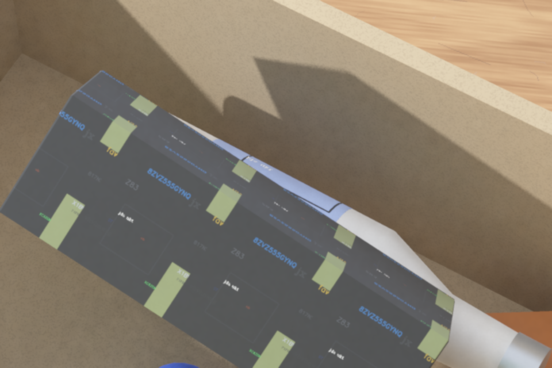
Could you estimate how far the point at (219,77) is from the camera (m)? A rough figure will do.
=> 1.17 m
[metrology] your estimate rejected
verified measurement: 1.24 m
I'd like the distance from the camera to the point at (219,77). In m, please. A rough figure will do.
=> 1.24 m
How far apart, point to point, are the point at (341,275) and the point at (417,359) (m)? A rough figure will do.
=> 0.05 m
